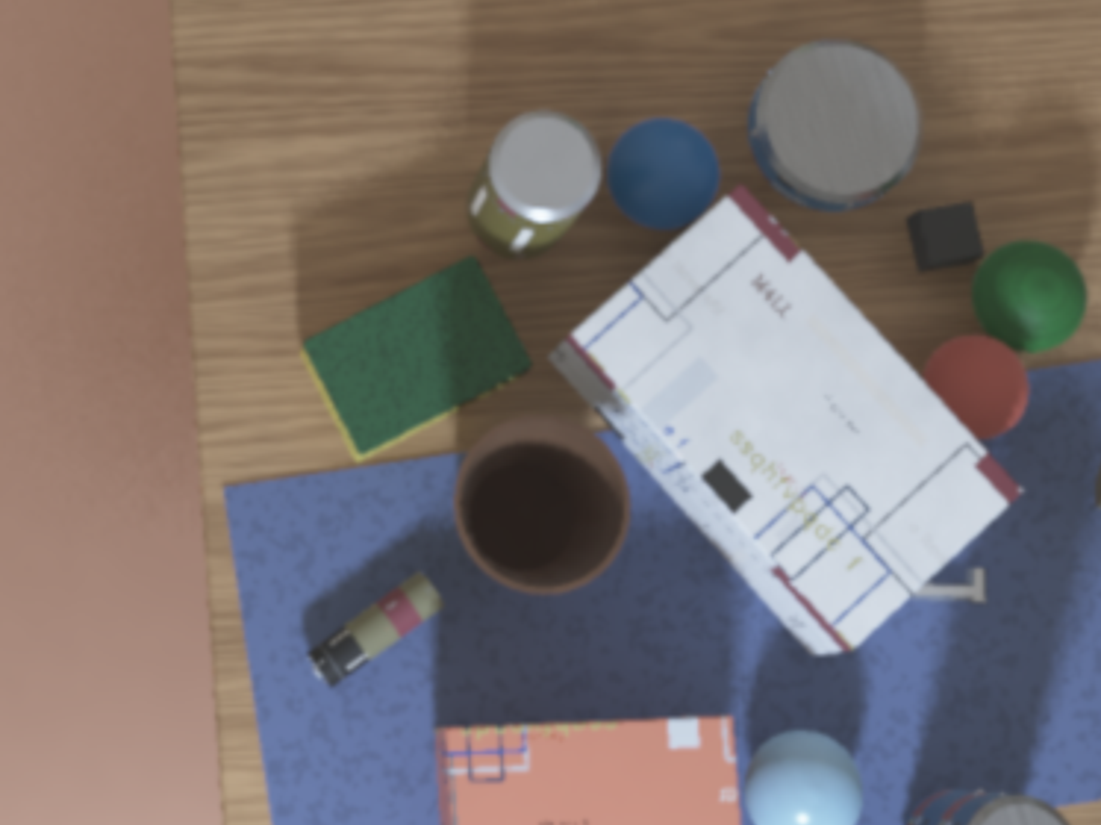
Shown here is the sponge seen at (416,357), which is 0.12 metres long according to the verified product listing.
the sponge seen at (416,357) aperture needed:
0.07 metres
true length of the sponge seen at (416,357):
0.12 metres
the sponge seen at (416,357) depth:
1.88 metres
